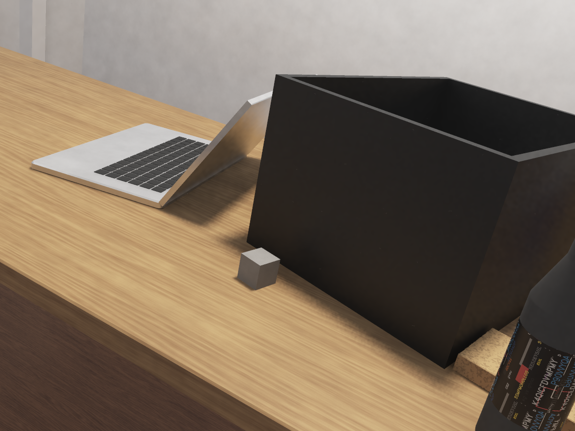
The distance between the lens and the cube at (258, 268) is 0.635 m.
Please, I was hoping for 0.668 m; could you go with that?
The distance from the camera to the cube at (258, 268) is 0.635 m.
